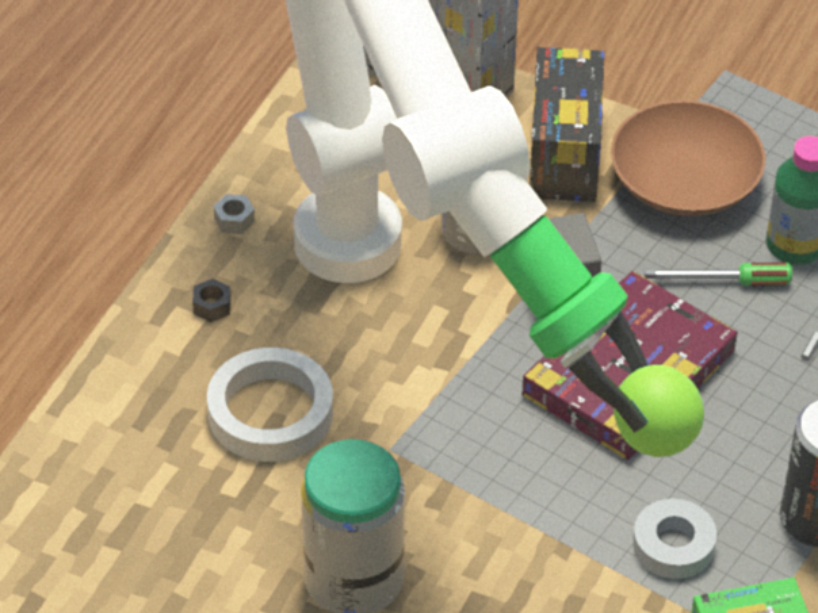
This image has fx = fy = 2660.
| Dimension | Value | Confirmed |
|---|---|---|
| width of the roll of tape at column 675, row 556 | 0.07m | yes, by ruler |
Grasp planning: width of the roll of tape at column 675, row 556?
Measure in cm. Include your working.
Physical size = 7.0 cm, as given
Answer: 7.0 cm
